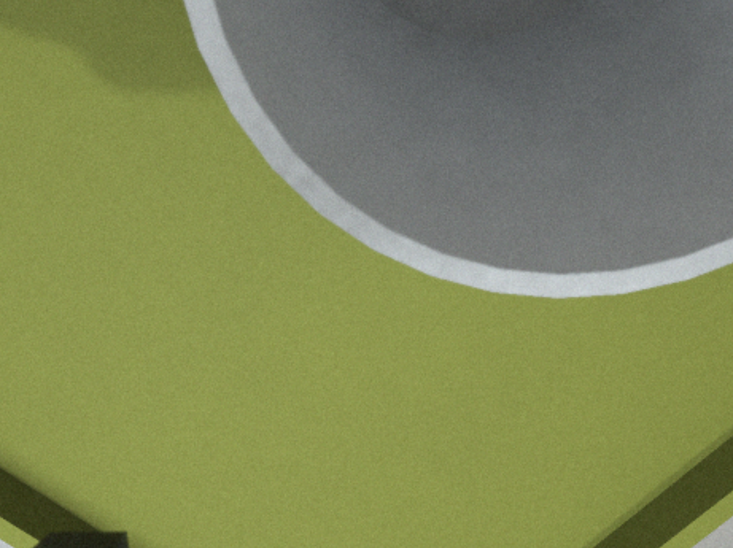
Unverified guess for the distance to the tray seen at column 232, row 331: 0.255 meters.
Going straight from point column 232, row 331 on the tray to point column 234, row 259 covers 0.017 meters.
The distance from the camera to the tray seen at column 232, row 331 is 0.205 meters.
